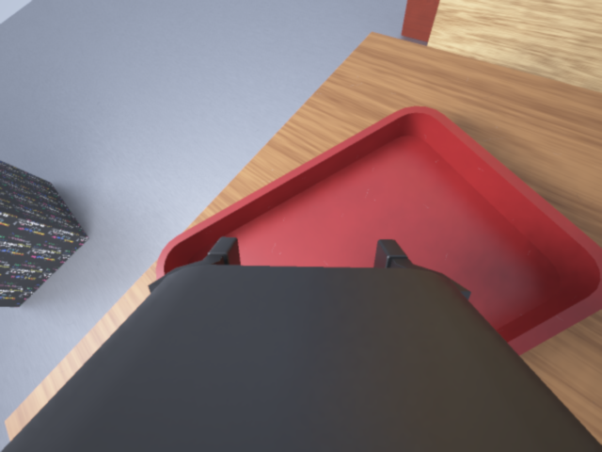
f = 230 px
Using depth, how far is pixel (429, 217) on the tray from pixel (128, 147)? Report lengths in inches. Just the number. 63
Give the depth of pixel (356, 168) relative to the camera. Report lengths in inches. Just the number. 9
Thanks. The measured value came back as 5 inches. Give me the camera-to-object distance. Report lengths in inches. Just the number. 5
